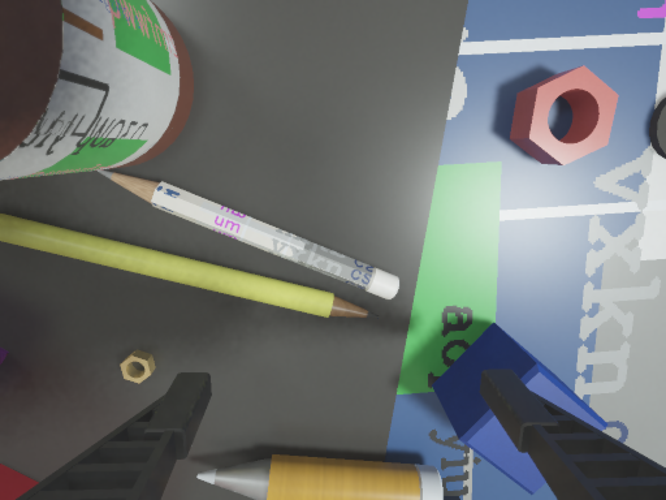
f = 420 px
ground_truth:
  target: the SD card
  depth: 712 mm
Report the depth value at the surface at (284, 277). 149 mm.
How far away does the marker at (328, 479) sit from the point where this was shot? 153 mm.
